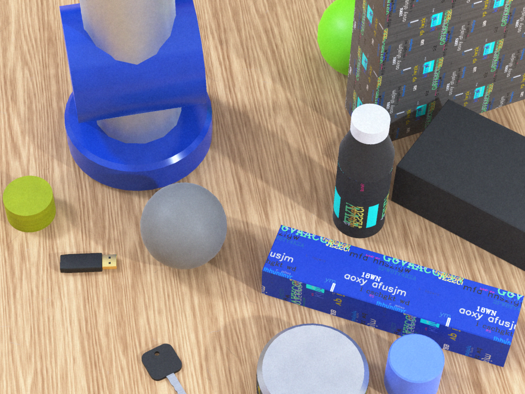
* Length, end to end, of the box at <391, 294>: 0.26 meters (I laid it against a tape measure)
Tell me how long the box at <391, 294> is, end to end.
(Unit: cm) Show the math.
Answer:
Actual span ≈ 26.0 cm (from the question)
There's nothing to calculate: the length is 26.0 cm.
